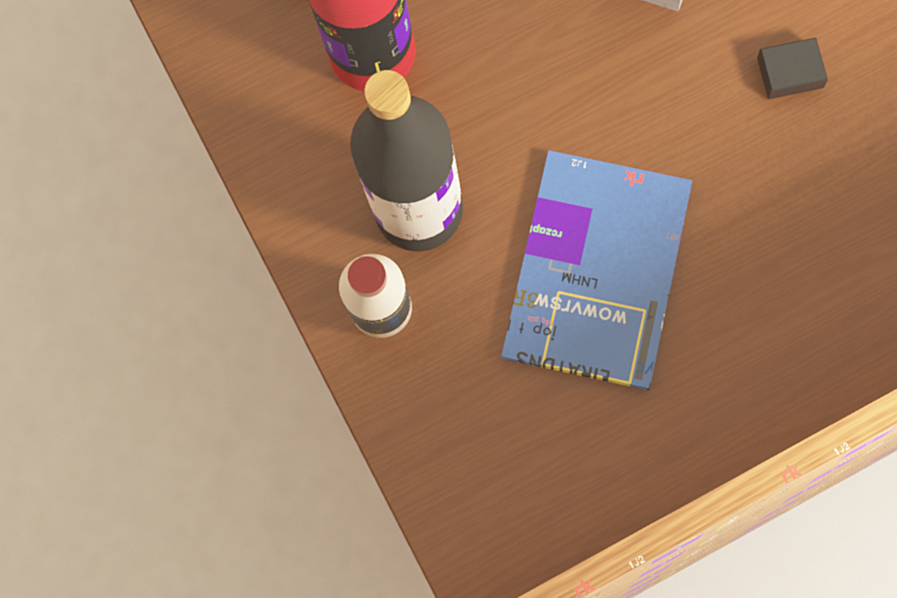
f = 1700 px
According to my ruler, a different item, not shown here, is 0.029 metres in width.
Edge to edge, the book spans 0.13 metres.
